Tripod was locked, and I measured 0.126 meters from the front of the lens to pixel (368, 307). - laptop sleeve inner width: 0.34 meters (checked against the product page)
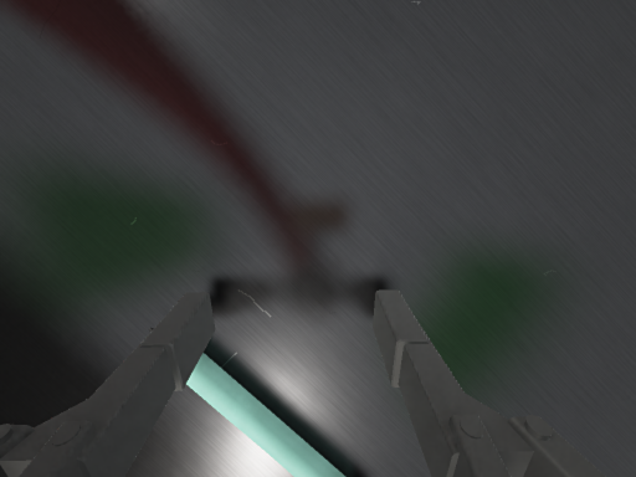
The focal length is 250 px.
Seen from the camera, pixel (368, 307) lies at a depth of 0.126 meters.
